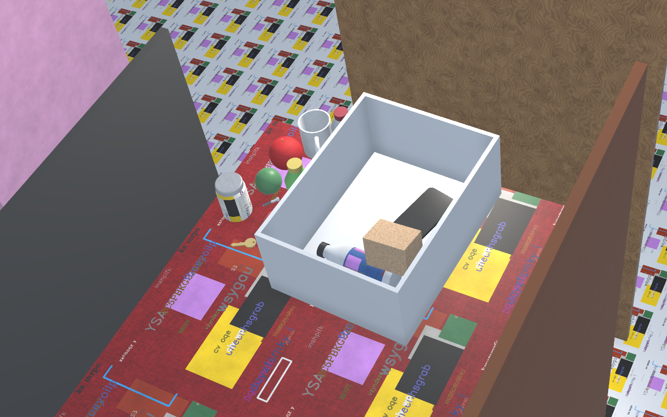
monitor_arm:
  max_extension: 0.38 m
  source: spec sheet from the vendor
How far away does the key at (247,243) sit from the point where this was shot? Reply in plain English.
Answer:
The depth is 2.1 m.
